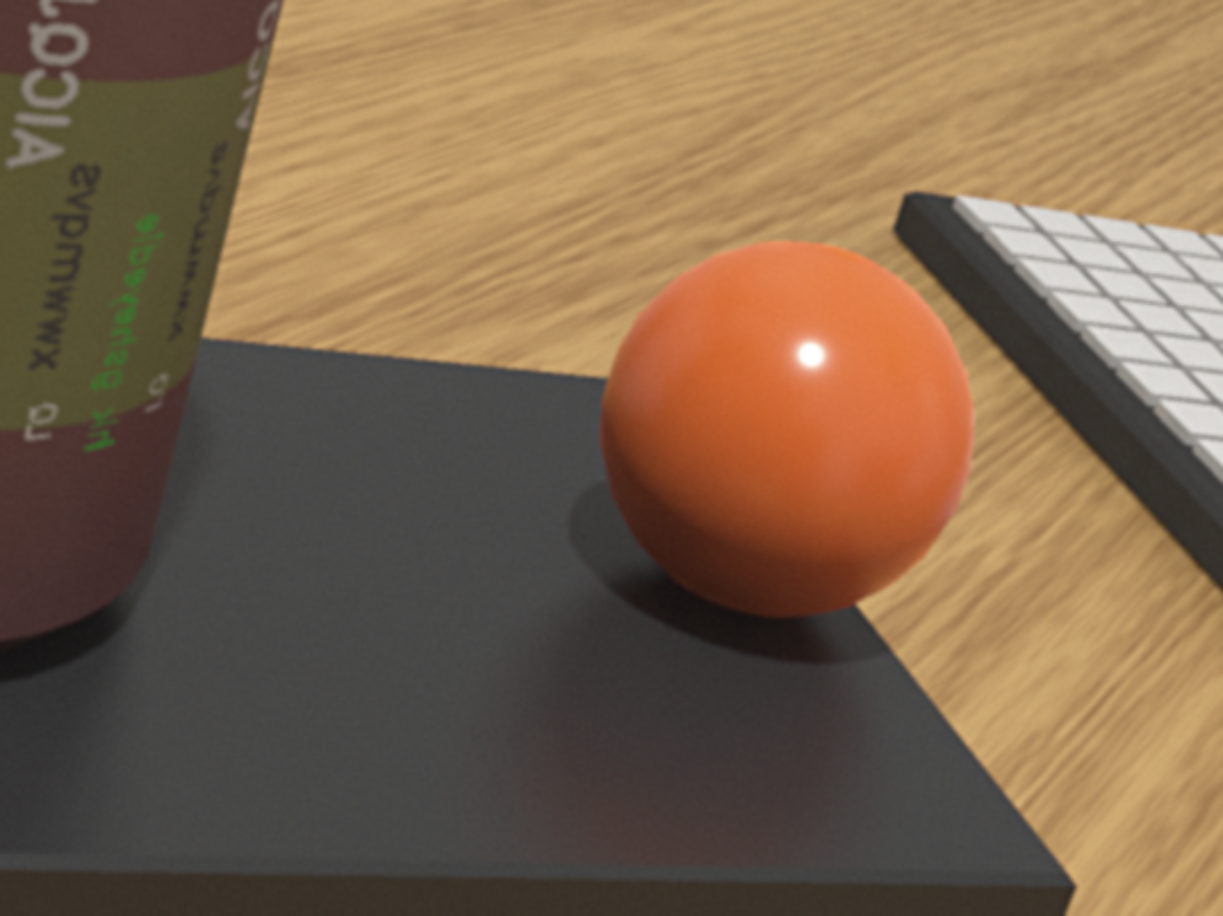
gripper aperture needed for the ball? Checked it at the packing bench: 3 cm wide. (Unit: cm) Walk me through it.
True span ≈ 3.0 cm (given)
So the width is 3.0 cm.
